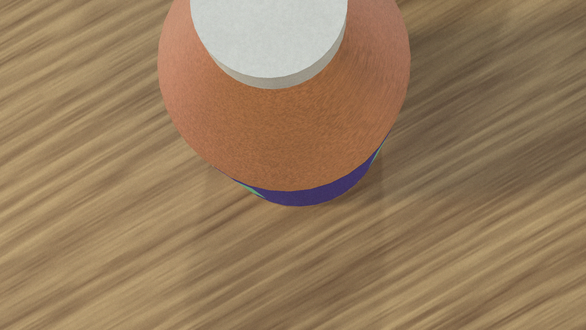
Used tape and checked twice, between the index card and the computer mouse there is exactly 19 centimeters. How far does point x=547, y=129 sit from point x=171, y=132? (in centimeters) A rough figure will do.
roughly 15 centimeters

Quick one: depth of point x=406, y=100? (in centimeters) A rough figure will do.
roughly 37 centimeters

